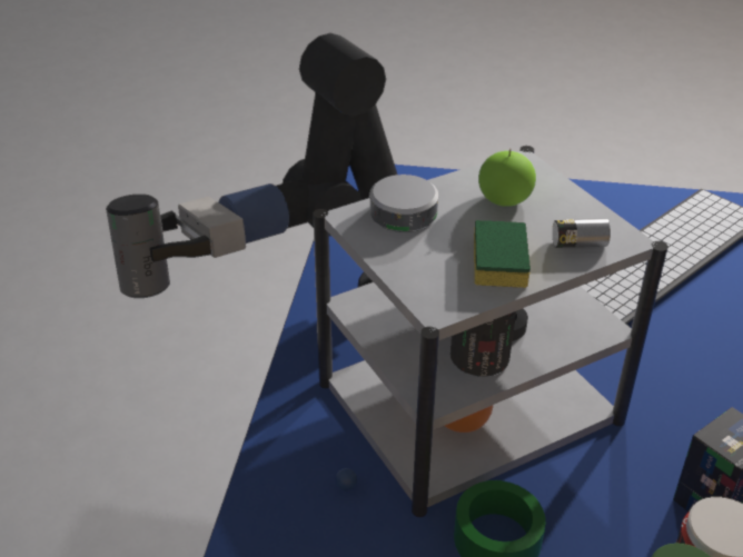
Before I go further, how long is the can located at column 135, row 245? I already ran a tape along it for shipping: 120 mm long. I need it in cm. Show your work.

Actual size ≈ 12.0 cm, as given
No estimate is needed, so the answer is 12.0 cm.
